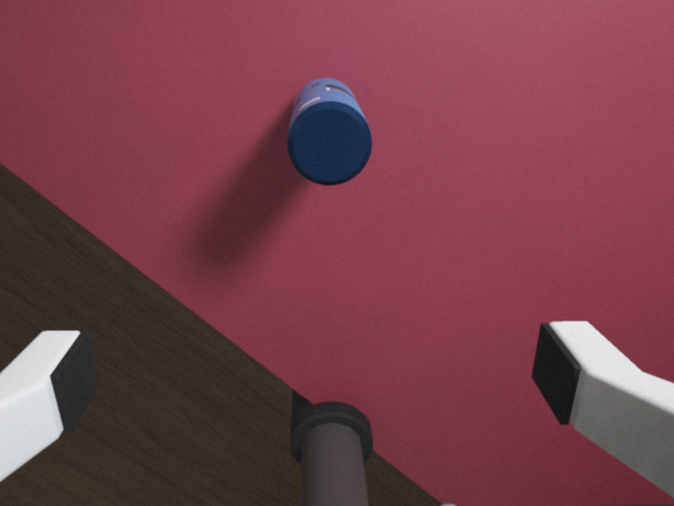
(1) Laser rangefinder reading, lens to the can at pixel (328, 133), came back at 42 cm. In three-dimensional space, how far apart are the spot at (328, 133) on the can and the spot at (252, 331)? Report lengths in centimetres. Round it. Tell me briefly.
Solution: It comes to 34 cm.
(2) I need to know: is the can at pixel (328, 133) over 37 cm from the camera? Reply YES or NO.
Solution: YES
